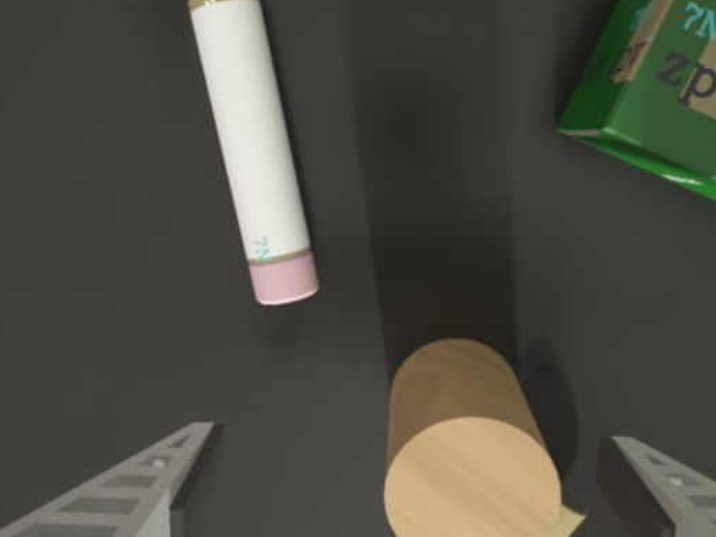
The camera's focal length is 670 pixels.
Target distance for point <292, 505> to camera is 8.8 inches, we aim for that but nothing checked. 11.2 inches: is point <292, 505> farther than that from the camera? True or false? false
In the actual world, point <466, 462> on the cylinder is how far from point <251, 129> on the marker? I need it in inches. about 3.6 inches
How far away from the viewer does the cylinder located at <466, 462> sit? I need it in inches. about 5.3 inches
